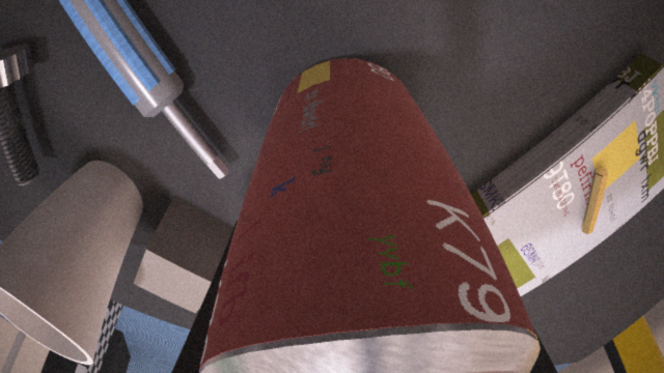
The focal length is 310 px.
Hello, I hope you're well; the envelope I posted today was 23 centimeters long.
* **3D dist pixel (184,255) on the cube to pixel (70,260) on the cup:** 6 centimeters
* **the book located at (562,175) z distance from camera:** 14 centimeters
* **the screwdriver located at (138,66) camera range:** 10 centimeters
